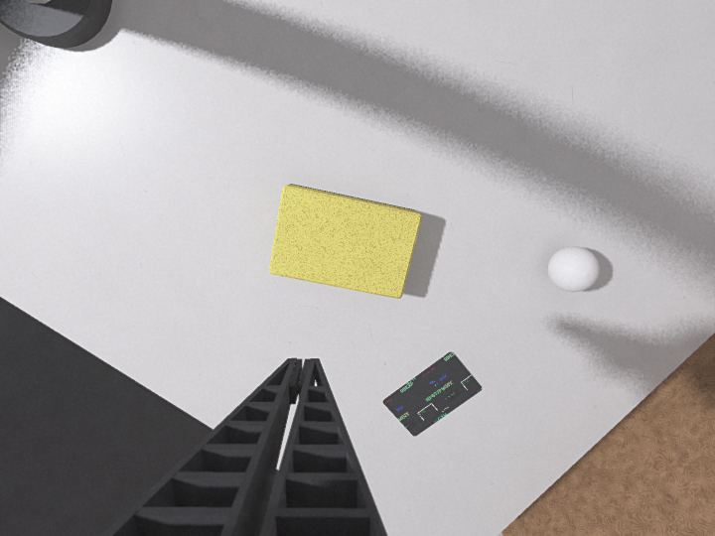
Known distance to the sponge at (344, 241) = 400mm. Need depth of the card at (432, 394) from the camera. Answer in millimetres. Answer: 486mm
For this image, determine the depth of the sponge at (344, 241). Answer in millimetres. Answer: 400mm
